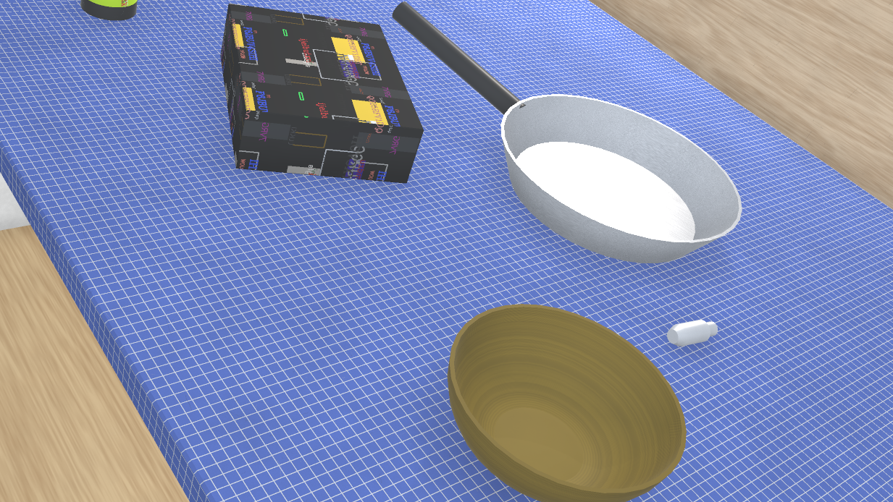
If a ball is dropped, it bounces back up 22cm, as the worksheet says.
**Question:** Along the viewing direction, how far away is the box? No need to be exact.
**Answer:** Roughly 80cm.

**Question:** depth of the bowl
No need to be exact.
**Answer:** Roughly 66cm.

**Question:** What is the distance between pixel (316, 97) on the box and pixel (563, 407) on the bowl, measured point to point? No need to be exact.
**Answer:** Roughly 34cm.

